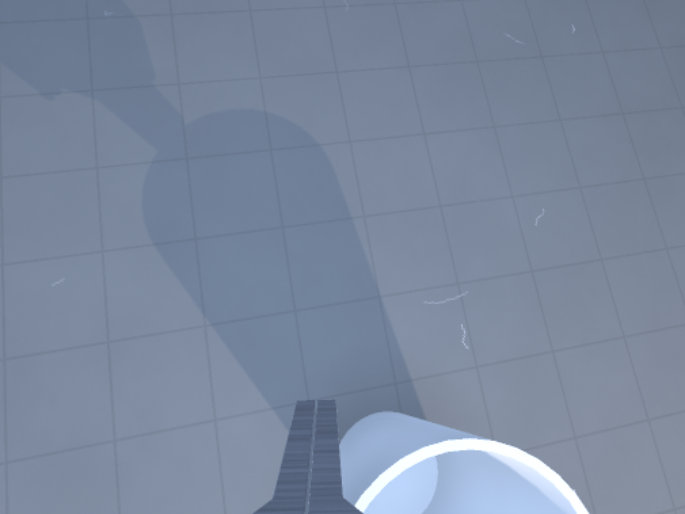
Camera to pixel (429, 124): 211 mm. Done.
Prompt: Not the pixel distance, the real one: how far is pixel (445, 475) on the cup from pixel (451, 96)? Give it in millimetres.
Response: 196 mm

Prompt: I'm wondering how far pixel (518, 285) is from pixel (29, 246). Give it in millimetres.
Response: 241 mm

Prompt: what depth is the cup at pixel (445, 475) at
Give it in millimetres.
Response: That's 166 mm.

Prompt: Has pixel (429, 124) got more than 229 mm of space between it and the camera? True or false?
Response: False

